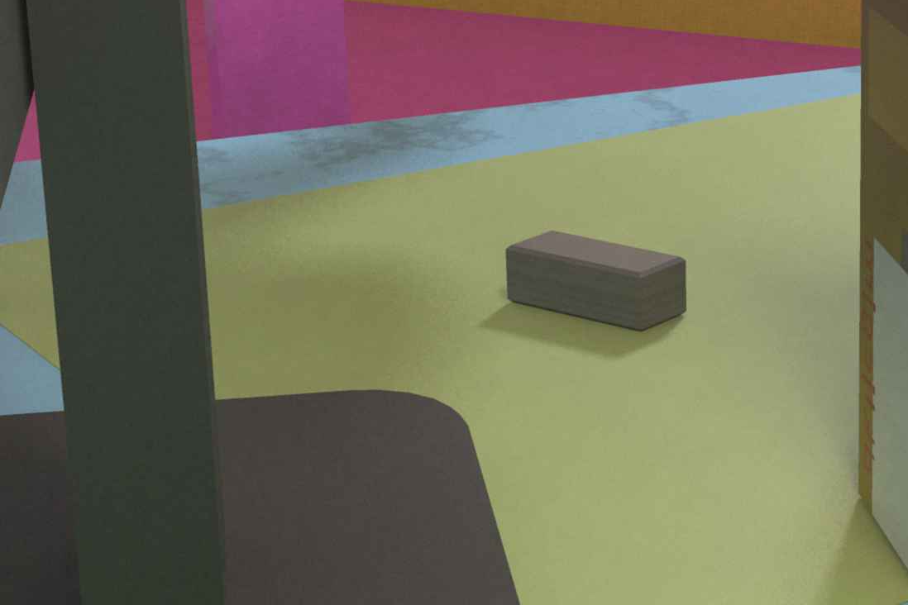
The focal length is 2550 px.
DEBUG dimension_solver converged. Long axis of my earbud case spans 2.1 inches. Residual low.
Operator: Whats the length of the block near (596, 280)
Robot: roughly 2 inches
